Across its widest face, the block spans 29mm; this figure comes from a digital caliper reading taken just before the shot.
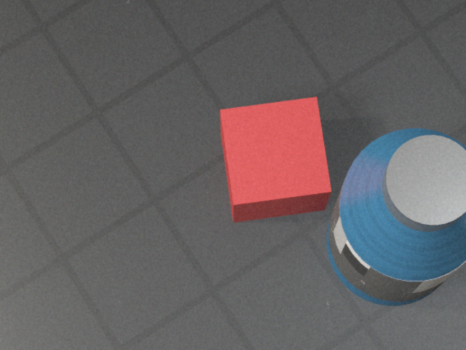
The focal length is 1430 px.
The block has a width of 29mm.
